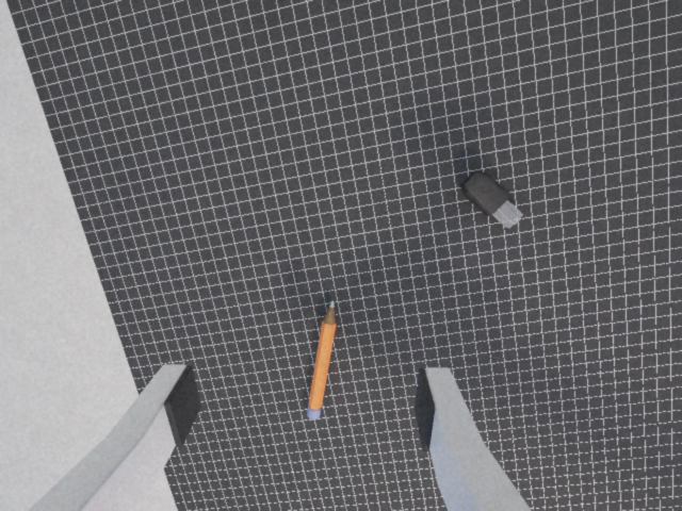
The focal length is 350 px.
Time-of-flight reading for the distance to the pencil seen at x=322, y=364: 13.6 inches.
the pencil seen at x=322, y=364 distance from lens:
13.6 inches
